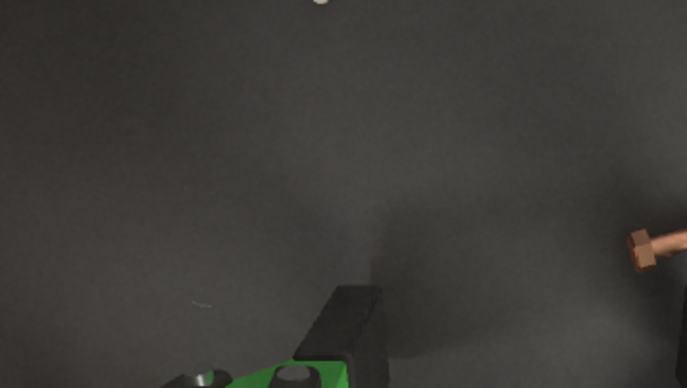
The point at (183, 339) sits 151 millimetres from the camera.
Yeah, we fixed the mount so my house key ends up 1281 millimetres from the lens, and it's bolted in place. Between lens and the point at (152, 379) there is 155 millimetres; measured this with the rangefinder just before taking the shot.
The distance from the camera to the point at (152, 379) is 155 millimetres.
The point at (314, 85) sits 135 millimetres from the camera.
